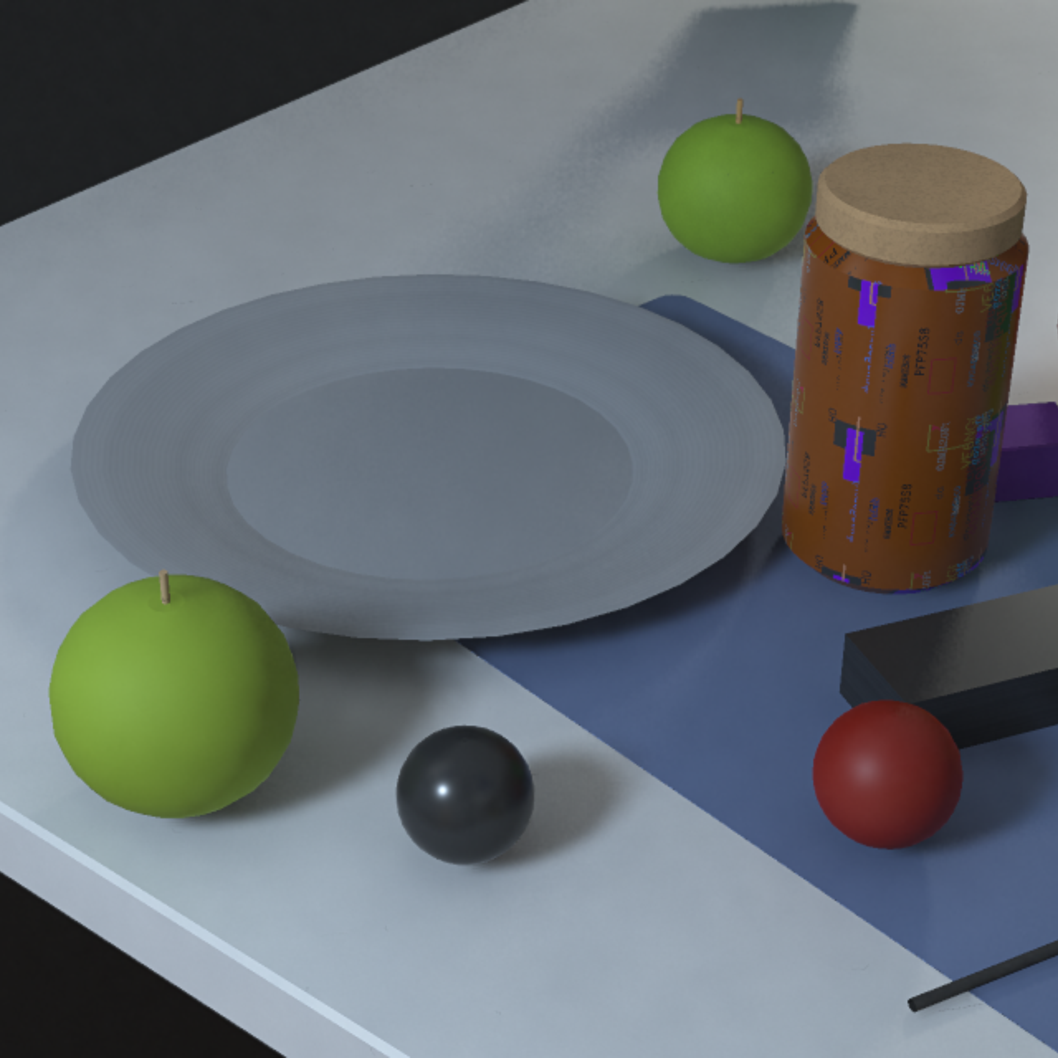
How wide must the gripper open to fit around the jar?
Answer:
Around 6.9 cm, I'd say.
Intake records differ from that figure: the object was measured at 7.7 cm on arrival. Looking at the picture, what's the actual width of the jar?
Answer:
7.7 cm wide.
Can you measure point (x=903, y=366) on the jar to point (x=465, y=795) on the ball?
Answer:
Straight line: 22.9 cm.
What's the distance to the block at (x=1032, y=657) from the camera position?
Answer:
The depth is 79.6 cm.
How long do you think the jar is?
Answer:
16.6 cm.
